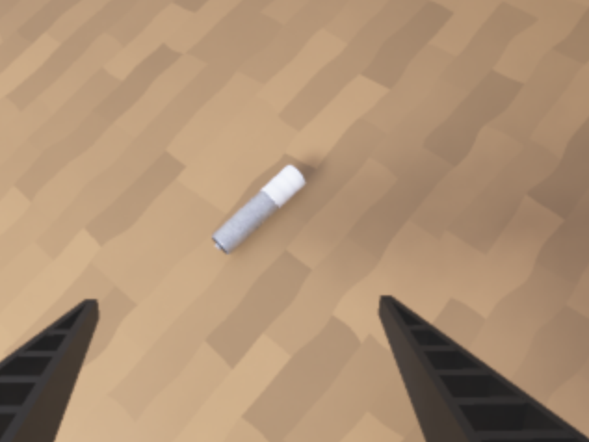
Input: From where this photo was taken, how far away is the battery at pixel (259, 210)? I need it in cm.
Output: 22.2
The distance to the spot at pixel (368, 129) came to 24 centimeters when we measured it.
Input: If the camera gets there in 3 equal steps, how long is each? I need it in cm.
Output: 8
